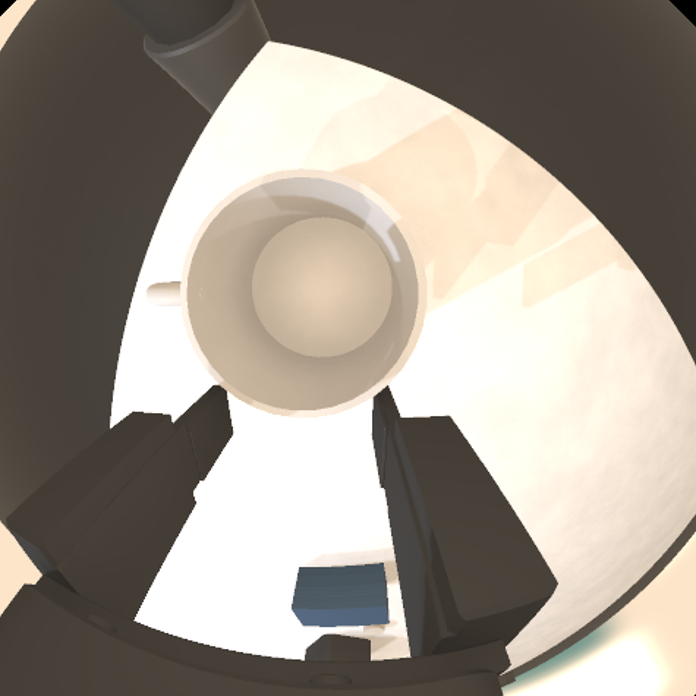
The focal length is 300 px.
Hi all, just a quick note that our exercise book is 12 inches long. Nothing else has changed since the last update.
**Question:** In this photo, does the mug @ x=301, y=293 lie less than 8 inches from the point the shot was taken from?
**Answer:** Yes

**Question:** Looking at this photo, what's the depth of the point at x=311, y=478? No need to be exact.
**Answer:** 8 inches

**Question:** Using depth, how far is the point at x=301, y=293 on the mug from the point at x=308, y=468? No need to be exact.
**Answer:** 5 inches

